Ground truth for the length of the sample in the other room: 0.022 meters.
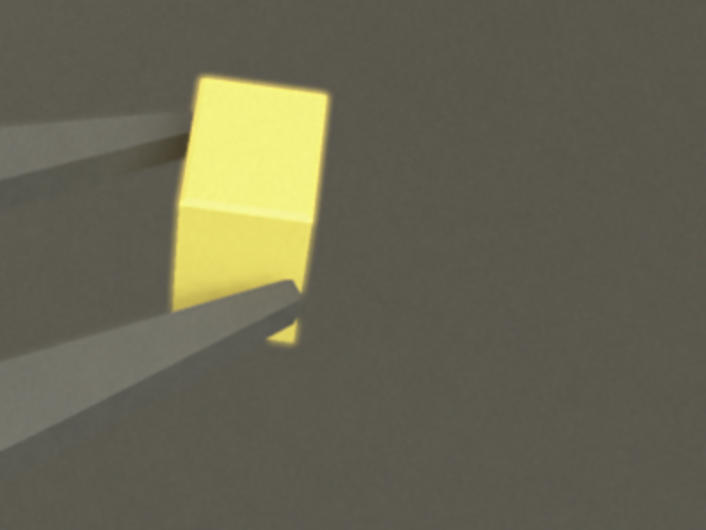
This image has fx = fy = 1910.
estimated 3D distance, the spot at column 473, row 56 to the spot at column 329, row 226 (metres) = 0.357
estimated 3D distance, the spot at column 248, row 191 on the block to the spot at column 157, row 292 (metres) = 1.61
